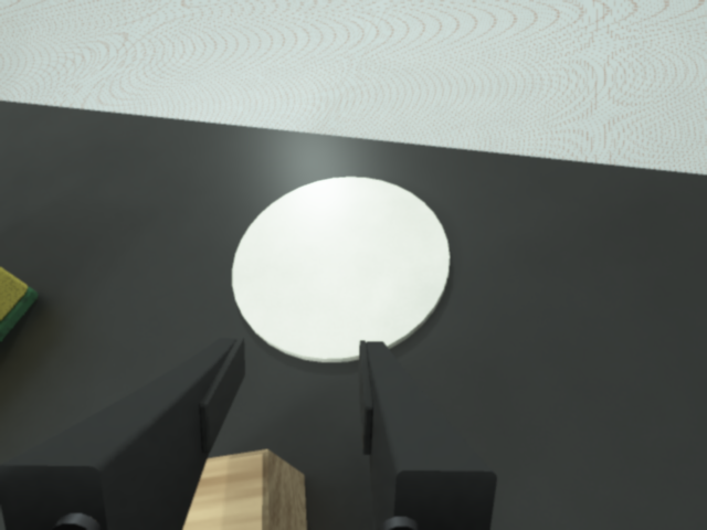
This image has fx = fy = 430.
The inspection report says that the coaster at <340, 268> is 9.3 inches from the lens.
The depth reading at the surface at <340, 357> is 8.2 inches.
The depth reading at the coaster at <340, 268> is 9.3 inches.
